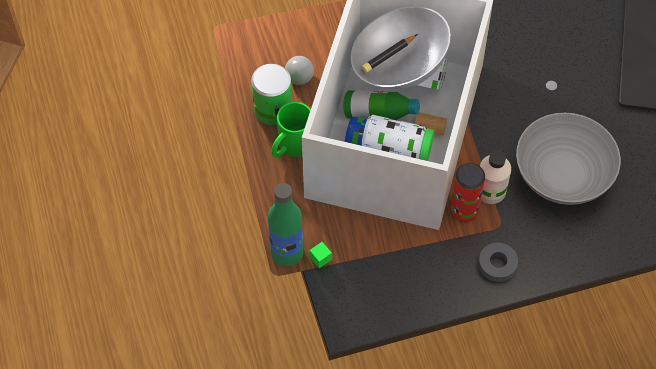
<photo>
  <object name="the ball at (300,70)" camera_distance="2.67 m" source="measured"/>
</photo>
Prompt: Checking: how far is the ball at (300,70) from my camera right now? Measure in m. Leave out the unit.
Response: 2.67

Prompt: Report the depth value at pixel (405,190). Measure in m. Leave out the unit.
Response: 2.47

